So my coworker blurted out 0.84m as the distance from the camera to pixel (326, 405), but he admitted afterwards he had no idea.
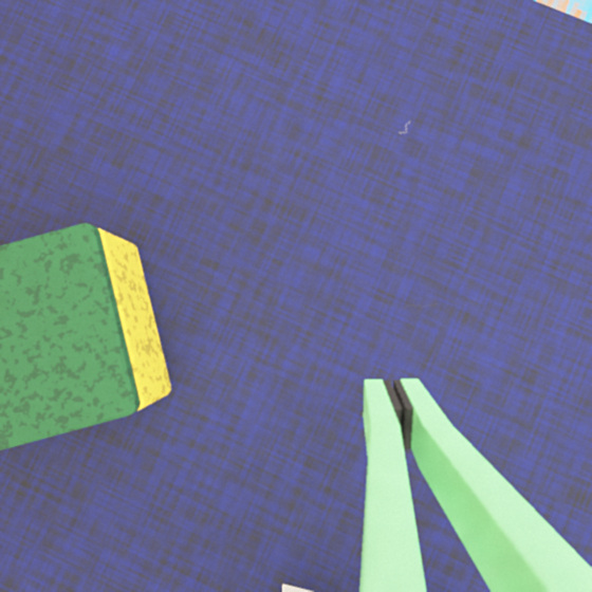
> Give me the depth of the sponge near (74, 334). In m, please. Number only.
0.13
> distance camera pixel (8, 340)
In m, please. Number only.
0.13
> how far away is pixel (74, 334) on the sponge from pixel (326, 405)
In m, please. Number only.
0.1
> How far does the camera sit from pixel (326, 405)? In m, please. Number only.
0.16
